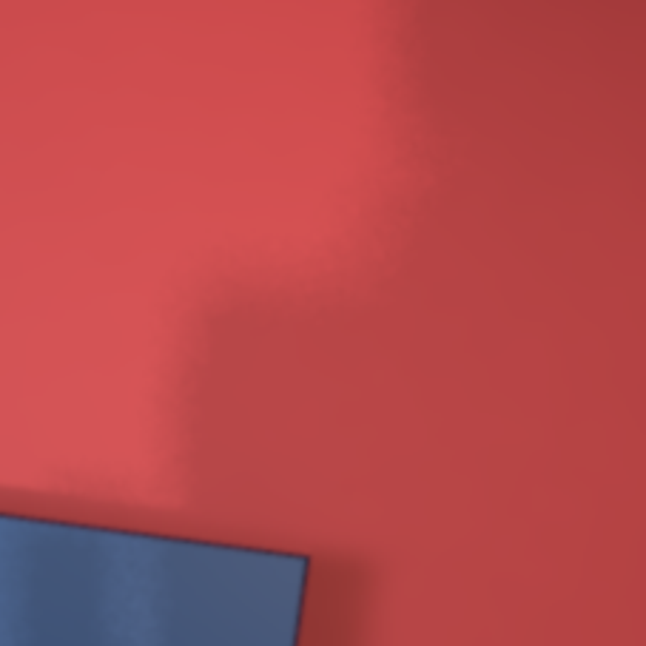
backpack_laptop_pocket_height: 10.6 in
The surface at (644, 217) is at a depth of 5.8 in.
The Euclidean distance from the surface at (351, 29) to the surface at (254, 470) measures 2.7 in.
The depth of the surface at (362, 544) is 5.6 in.
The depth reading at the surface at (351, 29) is 6.1 in.
